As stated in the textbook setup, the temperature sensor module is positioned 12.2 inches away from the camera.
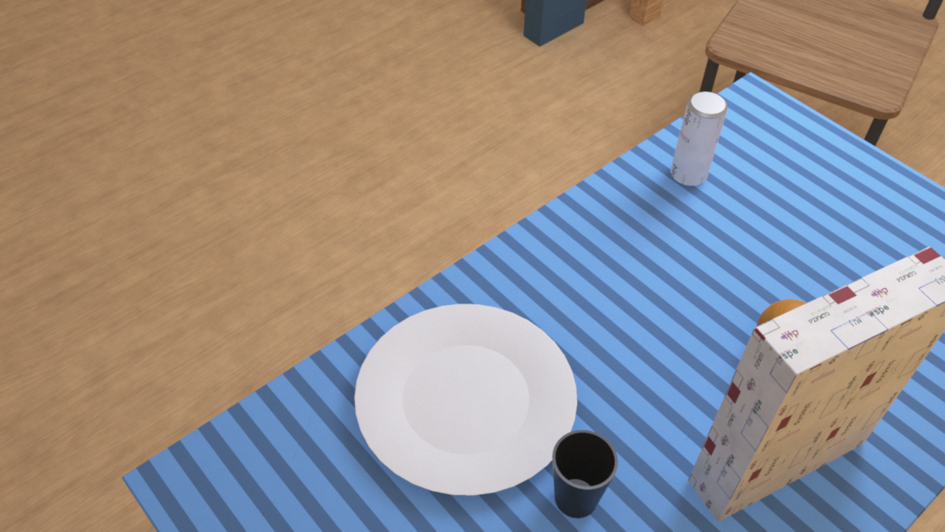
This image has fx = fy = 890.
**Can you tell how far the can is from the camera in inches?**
The can sits 47 inches from the camera.

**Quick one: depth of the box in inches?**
The box has a depth from the camera of 30.1 inches.

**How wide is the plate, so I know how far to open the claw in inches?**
Edge to edge, the plate spans 10 inches.

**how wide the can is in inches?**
The width across the can works out to 2 inches.

